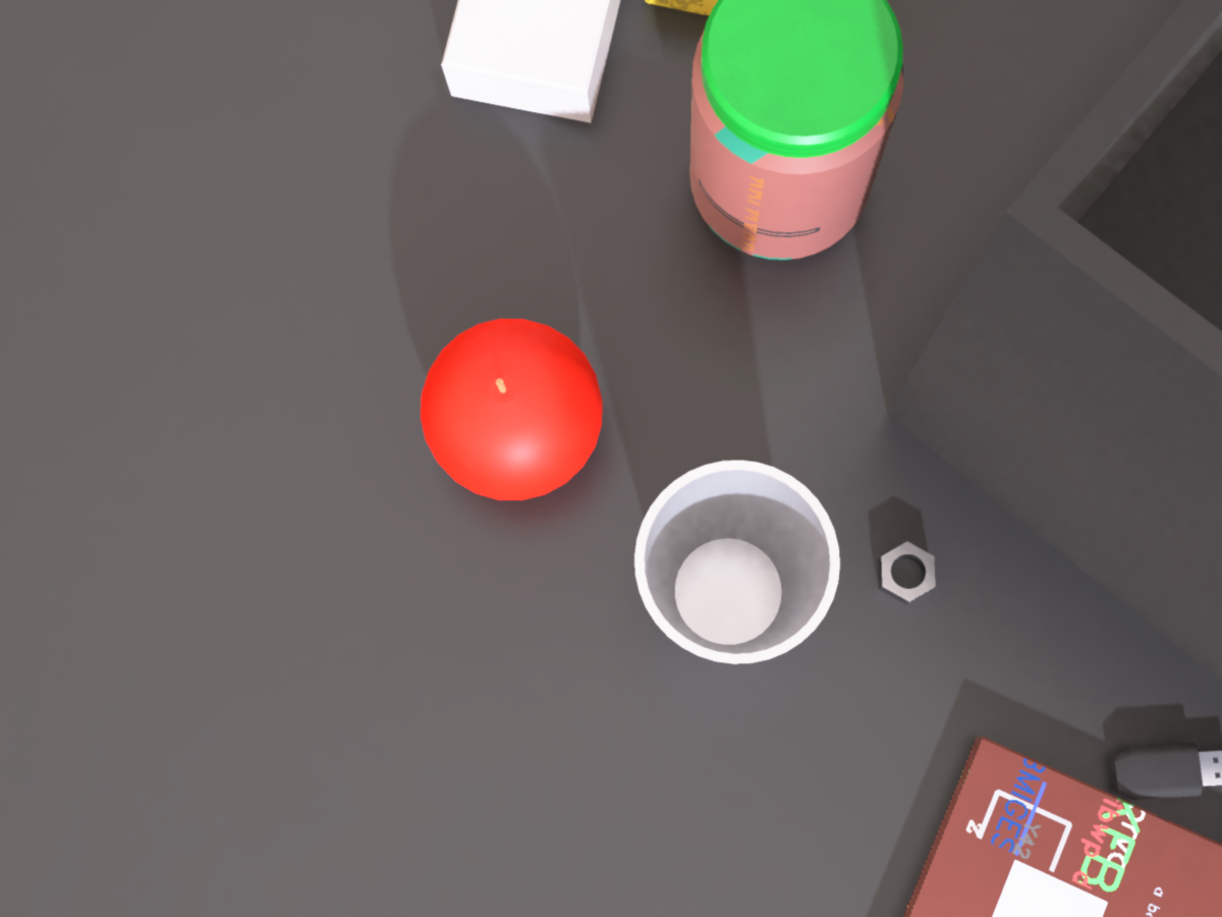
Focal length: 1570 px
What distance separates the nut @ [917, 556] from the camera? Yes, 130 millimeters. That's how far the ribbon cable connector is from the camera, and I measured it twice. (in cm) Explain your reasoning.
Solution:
True span ~ 2.3 cm
Edges: (879, 588), (933, 557)
Span in the image = sqrt((933 - 879)**2 + (588 - 557)**2) = 62 px
Depth = focal length * true span / span in the image = 1570 * 2.3 / 62 = 58.2 cm
